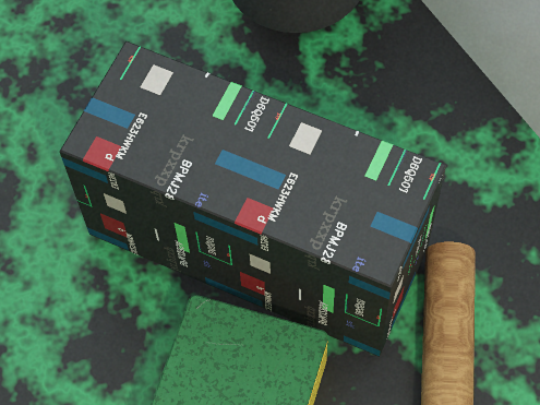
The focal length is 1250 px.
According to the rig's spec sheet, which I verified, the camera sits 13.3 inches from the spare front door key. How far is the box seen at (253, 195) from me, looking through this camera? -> 22 inches
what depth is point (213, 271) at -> 24.3 inches
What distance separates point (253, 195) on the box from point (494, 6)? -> 6.9 inches
